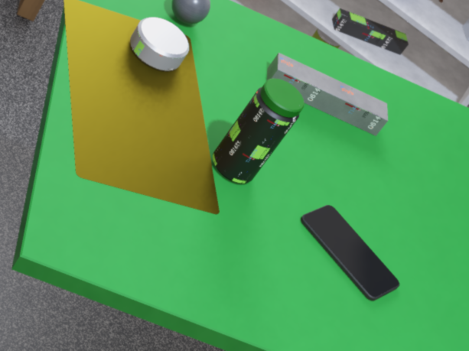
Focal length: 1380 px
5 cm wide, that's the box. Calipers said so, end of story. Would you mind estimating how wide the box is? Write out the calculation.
Actual span = 5.0 cm, as given
There's nothing to calculate: the width is 5.0 cm.
